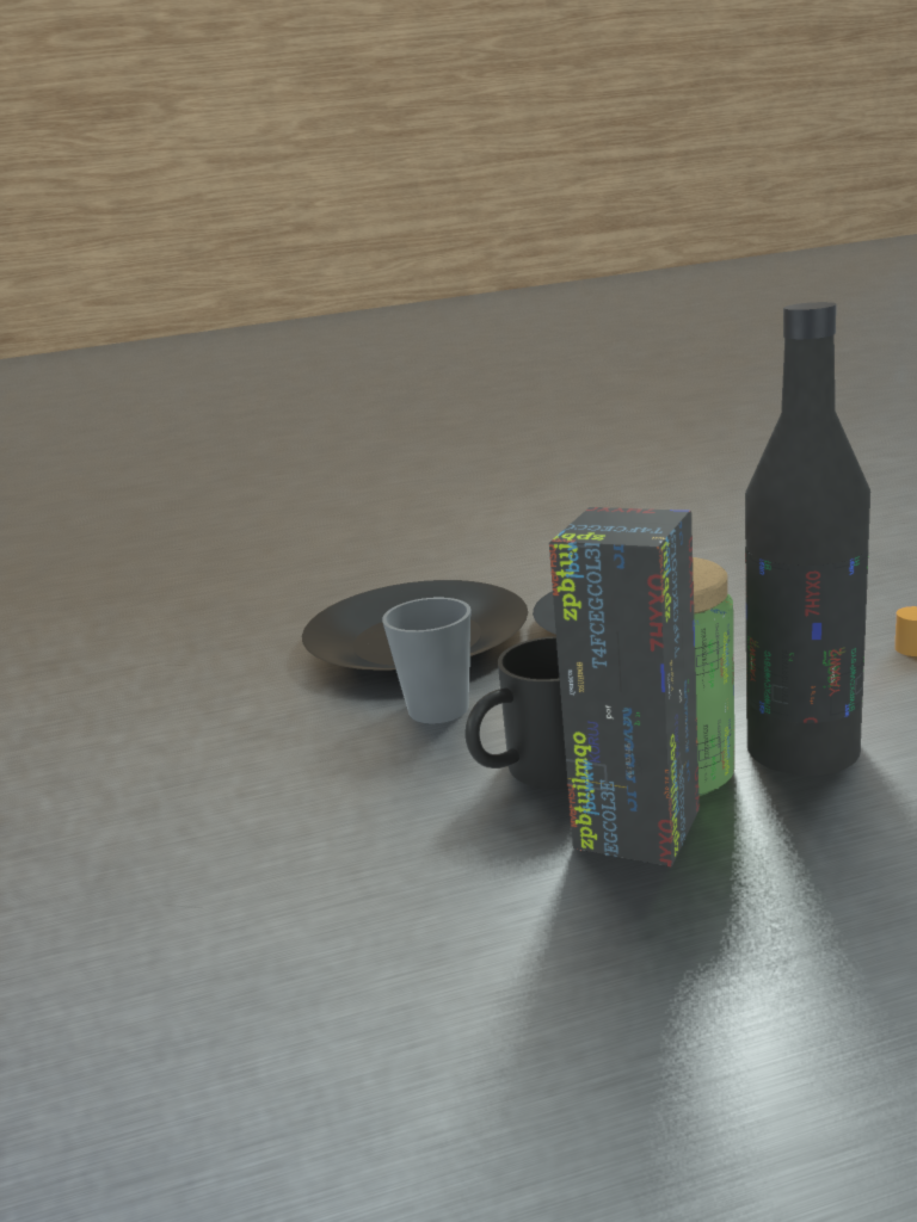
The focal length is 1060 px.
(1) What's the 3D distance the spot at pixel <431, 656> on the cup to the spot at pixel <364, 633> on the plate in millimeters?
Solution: 219mm
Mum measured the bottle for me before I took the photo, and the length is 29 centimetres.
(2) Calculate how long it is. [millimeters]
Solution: 290mm
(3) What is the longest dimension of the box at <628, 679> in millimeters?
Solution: 202mm
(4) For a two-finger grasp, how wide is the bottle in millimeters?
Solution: 71mm
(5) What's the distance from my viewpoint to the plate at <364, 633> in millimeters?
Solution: 968mm
